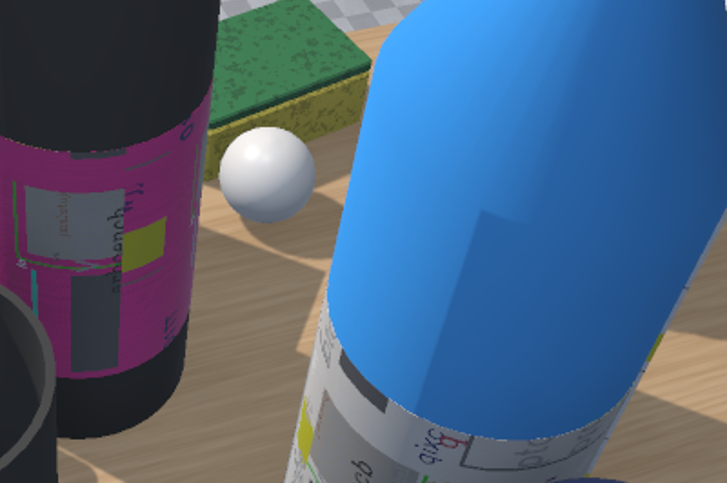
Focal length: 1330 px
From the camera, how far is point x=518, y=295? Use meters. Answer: 0.311 m
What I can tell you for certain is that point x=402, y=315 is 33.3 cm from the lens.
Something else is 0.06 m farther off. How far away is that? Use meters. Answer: 0.393 m
